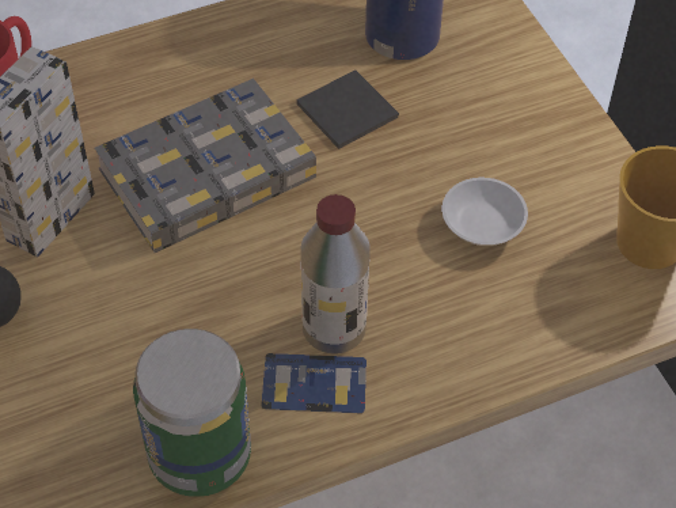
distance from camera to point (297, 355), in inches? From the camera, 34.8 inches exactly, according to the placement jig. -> 34.8 inches
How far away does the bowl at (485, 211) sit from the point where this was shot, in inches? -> 37.6 inches
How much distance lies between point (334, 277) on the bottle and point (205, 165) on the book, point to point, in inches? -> 7.2 inches
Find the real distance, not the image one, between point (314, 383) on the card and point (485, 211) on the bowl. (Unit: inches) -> 7.4 inches
